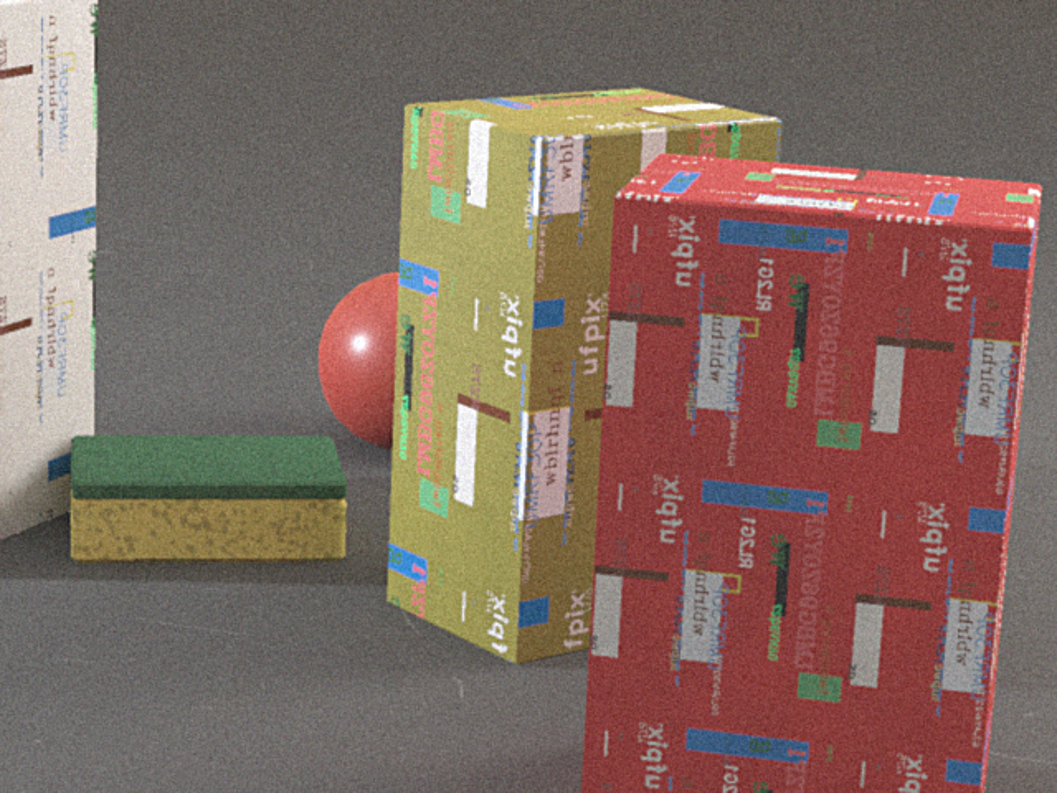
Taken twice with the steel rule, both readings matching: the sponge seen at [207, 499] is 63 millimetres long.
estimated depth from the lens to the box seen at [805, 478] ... 497 millimetres.
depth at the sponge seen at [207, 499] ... 658 millimetres.
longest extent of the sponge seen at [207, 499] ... 63 millimetres.
